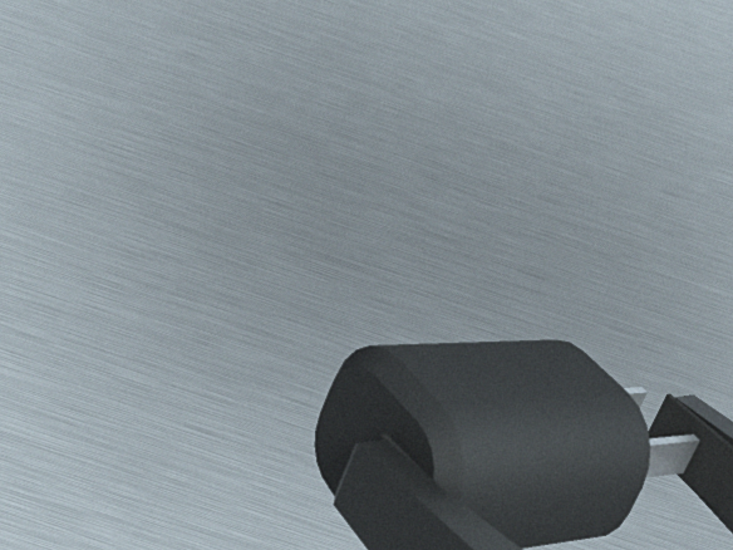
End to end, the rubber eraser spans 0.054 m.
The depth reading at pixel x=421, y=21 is 1.169 m.
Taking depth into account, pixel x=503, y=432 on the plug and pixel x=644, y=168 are 0.888 m apart.
